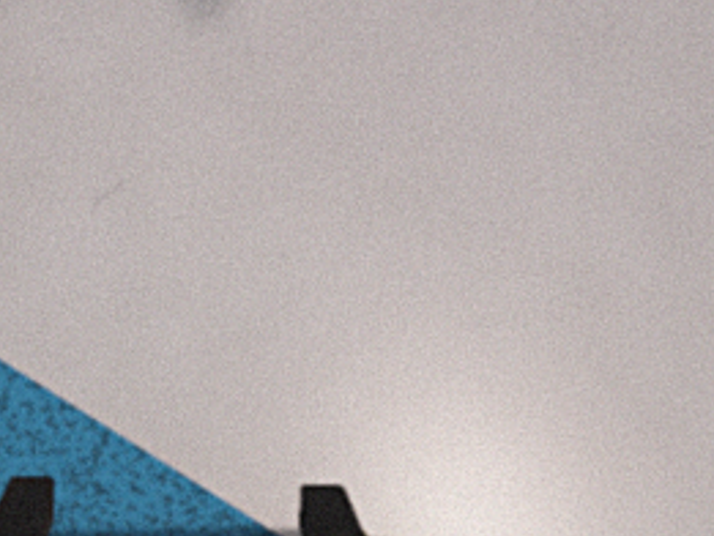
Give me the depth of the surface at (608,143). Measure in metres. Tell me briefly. Along the camera's viewing axis, the surface at (608,143) is 0.236 m out.
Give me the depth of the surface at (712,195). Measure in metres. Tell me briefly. Relative to the camera, the surface at (712,195) sits at a depth of 0.242 m.
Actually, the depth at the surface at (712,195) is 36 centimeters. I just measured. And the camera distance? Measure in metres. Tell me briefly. The range from the camera to the surface at (712,195) is 0.36 m.
